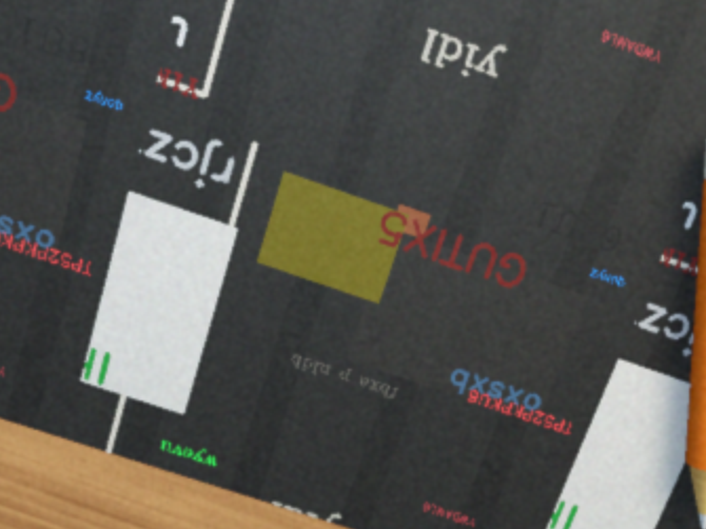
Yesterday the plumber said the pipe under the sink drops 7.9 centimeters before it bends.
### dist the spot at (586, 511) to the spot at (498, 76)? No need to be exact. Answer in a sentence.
The vector from the spot at (586, 511) to the spot at (498, 76) has a length of 14 centimeters.

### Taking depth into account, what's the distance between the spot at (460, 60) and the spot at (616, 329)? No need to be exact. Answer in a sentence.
From the spot at (460, 60) to the spot at (616, 329) it is 9 centimeters.

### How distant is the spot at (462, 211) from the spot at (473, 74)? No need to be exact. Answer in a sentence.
The segment joining the spot at (473, 74) and the spot at (462, 211) has a length of 4 centimeters.

